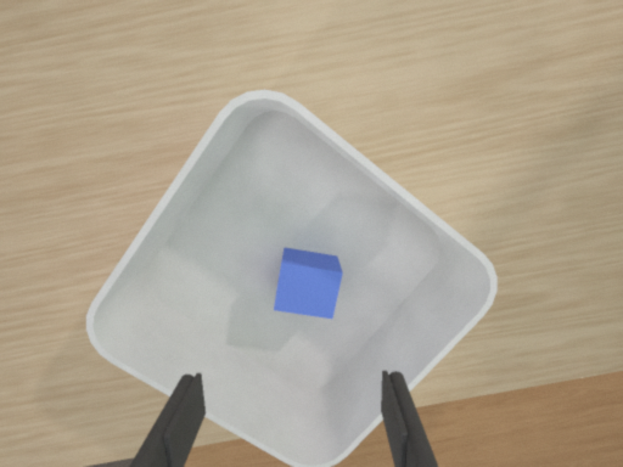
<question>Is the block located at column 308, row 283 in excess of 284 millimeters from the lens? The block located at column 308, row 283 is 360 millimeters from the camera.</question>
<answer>yes</answer>
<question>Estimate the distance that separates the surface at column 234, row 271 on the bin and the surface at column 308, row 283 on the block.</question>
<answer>103 millimeters</answer>
